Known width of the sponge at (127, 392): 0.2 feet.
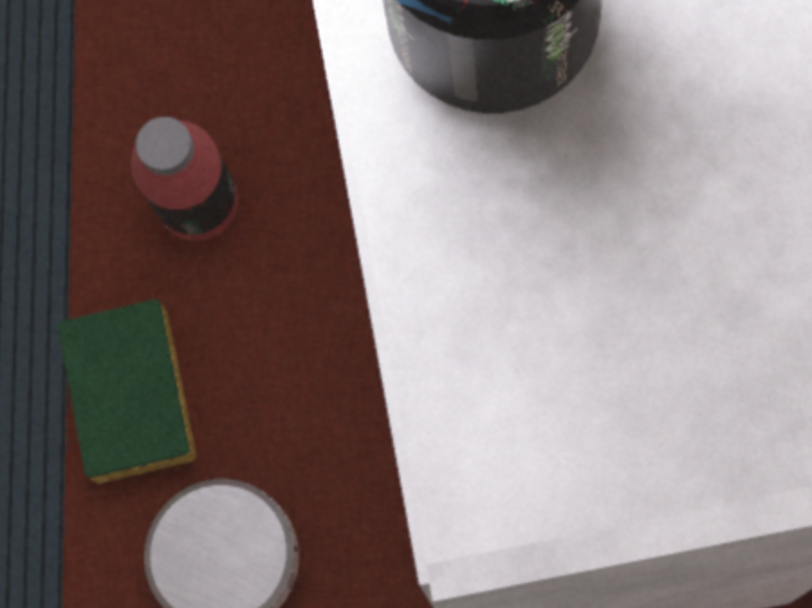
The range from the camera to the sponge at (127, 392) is 4 feet.
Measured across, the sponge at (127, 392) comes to 0.2 feet.
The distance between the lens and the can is 3.9 feet.
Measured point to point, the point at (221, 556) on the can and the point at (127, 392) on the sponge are 0.4 feet apart.
